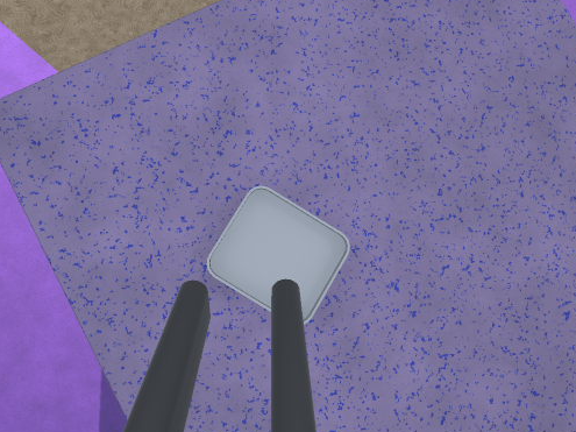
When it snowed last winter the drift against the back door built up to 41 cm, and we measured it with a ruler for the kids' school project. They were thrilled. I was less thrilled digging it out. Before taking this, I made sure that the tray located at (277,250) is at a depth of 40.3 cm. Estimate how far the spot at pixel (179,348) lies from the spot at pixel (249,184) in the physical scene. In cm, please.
I get 32.6 cm.
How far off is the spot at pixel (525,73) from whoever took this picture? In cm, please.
That's 45.2 cm.
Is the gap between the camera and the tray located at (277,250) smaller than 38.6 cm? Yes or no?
No.
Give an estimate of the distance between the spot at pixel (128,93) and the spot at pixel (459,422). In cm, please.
Straight line: 52.7 cm.
